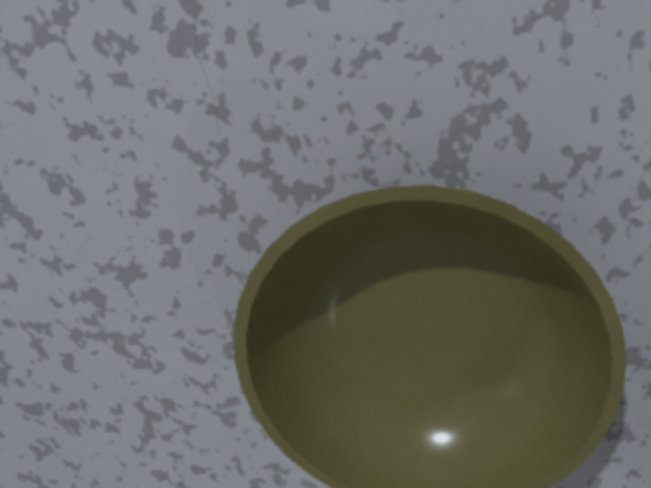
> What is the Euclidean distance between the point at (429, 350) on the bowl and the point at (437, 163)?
48 mm.
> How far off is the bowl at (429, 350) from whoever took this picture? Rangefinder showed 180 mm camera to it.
180 mm.
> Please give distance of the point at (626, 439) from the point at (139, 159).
147 mm.
